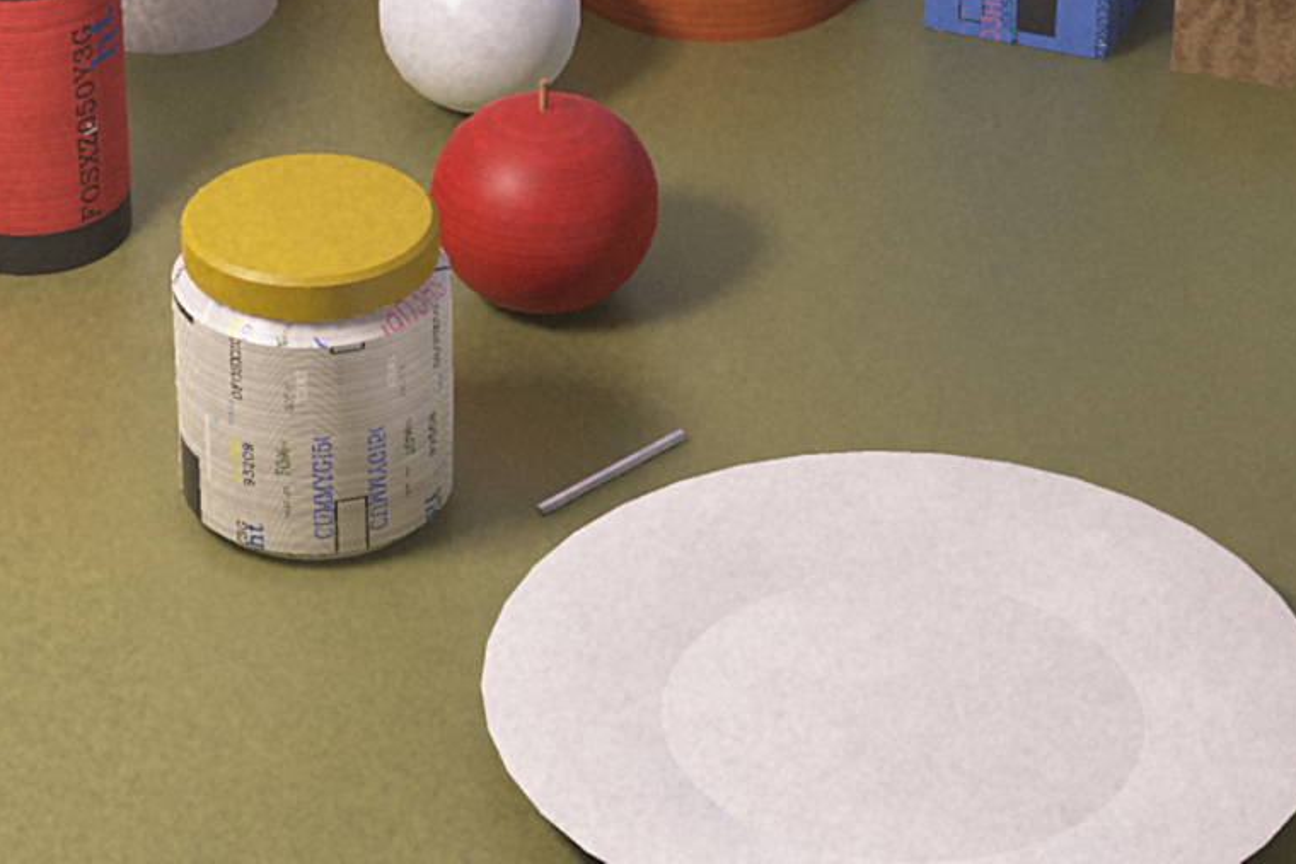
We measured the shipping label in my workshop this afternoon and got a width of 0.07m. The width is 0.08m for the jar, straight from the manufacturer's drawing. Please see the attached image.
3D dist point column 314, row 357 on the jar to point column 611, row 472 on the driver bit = 0.12m.
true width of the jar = 0.08m.
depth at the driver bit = 1.52m.
